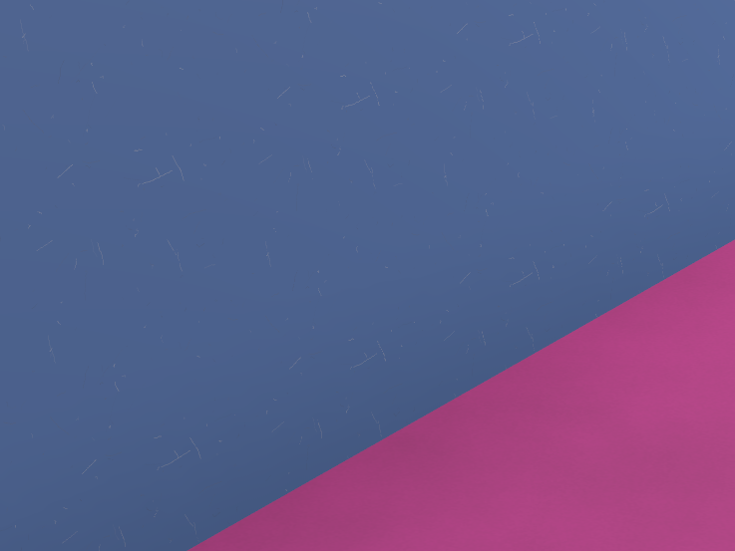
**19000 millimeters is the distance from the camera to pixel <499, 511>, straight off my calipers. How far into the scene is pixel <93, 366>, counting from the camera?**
Close to 349 millimeters.

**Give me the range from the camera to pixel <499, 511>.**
About 389 millimeters, going by the photo. Is 19000 millimeters a typo?

